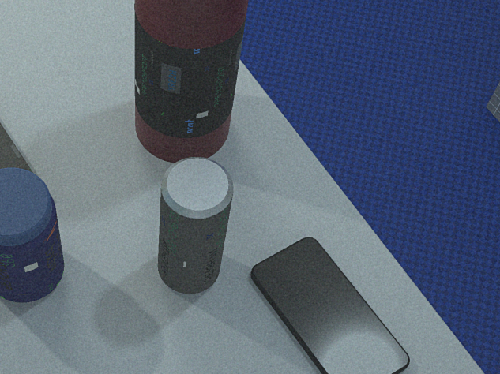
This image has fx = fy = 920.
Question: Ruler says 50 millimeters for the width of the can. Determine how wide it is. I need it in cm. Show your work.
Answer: Actual size = 5.0 cm (as stated)
There's nothing to calculate: the width is 5.0 cm.
